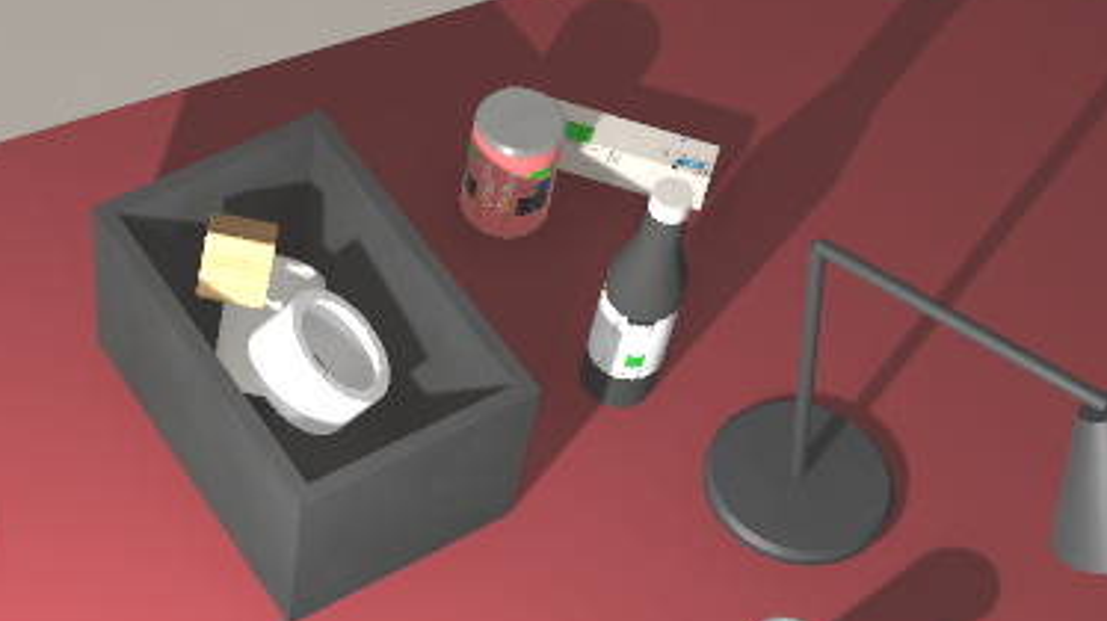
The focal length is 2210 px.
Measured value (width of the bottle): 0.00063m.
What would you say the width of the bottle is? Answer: It looks closer to 0.06m, so I'd double-check that 0.00063m.
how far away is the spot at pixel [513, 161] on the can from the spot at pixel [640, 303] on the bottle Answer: roughly 0.19m
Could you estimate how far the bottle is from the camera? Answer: That's 1.65m.
